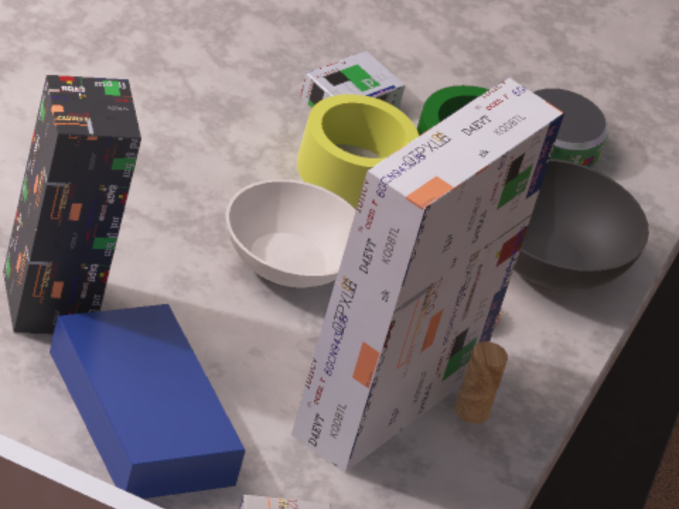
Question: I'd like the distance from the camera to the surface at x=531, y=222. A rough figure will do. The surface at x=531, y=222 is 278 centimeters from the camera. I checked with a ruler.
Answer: 278 centimeters

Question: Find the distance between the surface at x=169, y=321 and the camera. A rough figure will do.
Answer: approx. 257 centimeters

